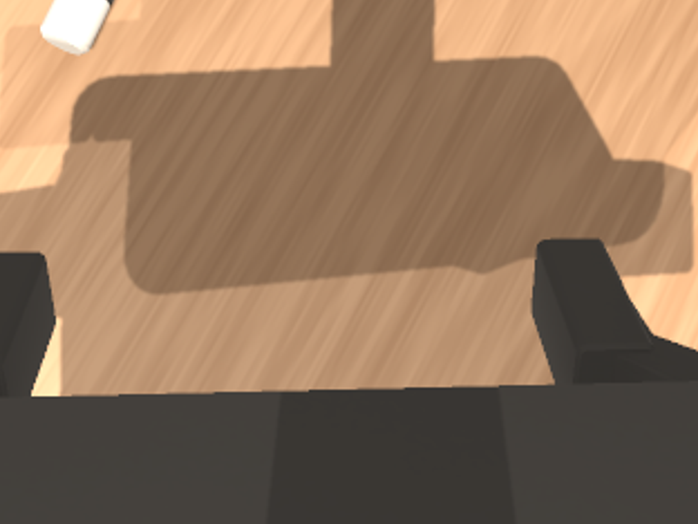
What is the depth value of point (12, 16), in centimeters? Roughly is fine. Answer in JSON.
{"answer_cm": 19}
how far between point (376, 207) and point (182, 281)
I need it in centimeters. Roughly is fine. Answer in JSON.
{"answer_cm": 4}
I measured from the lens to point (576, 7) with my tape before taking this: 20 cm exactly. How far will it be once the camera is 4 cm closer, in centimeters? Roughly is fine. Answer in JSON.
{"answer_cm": 16}
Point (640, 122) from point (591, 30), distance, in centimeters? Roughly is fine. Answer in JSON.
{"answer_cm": 2}
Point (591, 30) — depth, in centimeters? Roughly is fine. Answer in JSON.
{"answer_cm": 20}
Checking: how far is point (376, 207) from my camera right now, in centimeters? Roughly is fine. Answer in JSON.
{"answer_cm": 19}
